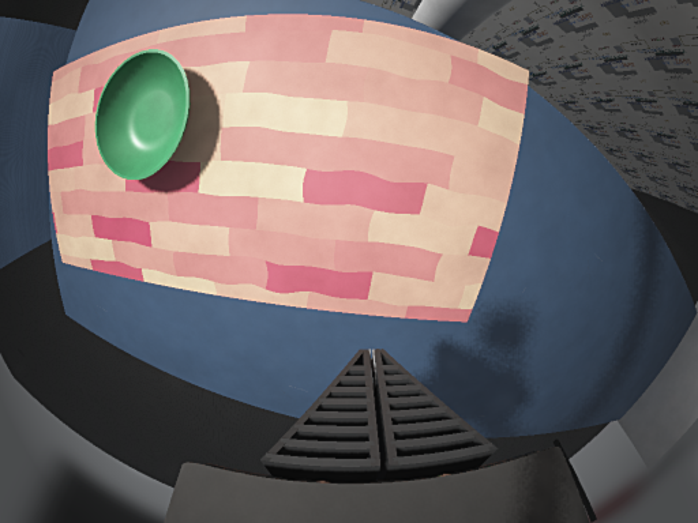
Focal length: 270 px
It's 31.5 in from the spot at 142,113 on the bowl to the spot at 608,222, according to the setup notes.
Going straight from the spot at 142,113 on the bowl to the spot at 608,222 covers 31.5 in.
